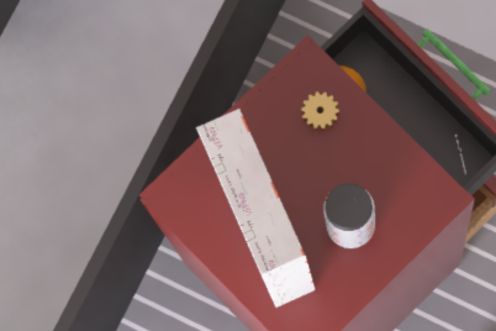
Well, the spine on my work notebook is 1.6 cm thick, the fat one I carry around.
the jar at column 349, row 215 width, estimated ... 6 cm
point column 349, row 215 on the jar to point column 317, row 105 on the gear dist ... 21 cm
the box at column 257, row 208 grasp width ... 5 cm
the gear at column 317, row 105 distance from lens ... 272 cm
